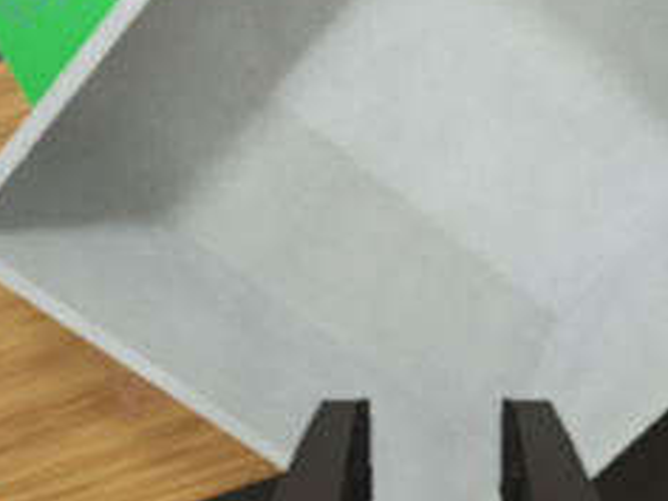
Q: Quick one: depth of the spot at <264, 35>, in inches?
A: 11.4
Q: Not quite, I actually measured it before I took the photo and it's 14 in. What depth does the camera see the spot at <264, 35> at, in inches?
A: 14
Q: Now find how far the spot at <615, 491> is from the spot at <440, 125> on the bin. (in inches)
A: 7.1
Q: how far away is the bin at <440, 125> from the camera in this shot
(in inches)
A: 14.5
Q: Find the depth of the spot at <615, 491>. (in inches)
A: 17.5
